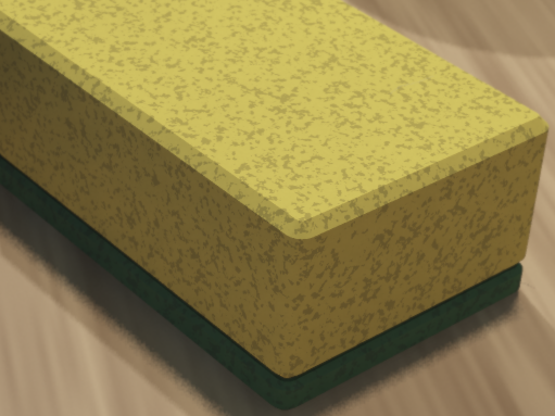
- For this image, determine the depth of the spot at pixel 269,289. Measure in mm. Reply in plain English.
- The camera is separated from the spot at pixel 269,289 by 274 mm.
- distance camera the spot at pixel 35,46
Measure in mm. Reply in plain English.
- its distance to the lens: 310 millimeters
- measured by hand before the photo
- Relative to the camera, the spot at pixel 35,46 sits at a depth of 310 mm.
